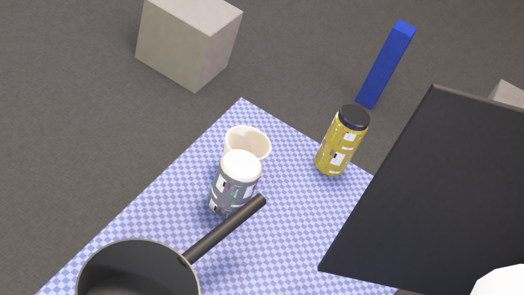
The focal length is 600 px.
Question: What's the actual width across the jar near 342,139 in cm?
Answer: 6.5 cm

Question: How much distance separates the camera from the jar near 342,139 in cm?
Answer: 114.4 cm

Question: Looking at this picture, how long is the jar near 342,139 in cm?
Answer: 15.4 cm

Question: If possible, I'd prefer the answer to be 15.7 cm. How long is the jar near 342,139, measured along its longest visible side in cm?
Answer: 15.4 cm

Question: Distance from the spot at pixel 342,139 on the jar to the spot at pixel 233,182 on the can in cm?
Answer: 25.9 cm

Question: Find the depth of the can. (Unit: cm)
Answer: 99.7 cm

